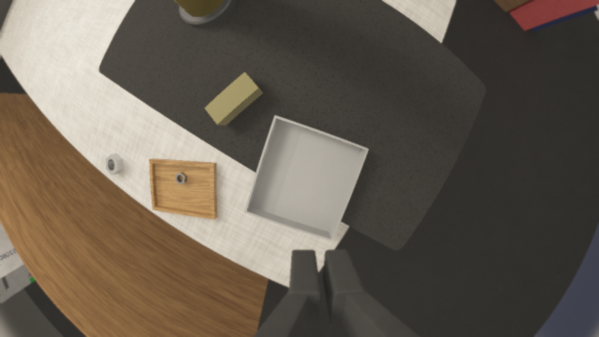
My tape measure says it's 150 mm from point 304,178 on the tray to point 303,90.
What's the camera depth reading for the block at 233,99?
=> 328 mm
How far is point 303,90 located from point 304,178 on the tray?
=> 150 mm
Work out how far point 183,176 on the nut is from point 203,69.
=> 200 mm
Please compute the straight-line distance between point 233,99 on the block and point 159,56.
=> 217 mm
